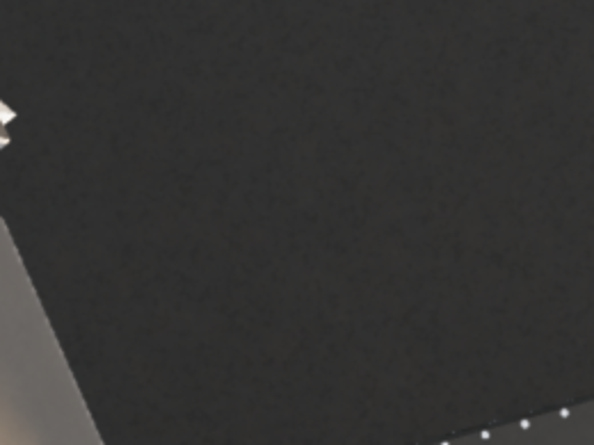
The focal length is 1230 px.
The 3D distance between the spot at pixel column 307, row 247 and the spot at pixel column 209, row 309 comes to 11.3 centimetres.
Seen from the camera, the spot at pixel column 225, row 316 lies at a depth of 119.4 centimetres.
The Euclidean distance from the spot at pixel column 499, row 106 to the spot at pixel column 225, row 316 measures 34.5 centimetres.
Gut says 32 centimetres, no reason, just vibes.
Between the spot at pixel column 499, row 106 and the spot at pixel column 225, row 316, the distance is 34.5 centimetres.
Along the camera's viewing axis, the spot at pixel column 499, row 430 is 58.3 centimetres out.
